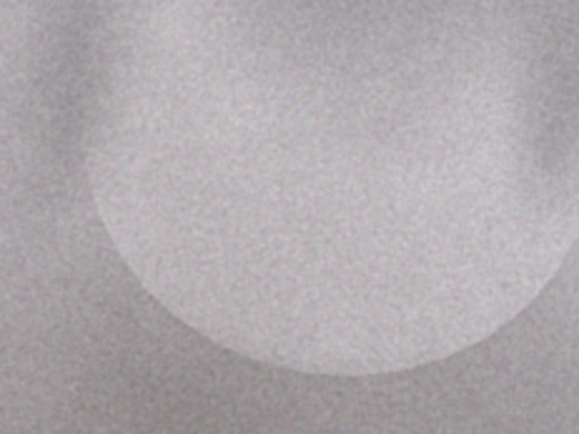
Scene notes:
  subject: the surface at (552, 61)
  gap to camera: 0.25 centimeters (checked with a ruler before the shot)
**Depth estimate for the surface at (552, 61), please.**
Roughly 17.9 centimeters. The 0.25 centimeters figure must have the wrong number or unit.

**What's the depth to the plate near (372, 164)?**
Depth: 17.1 centimeters.

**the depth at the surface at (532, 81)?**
17.7 centimeters.

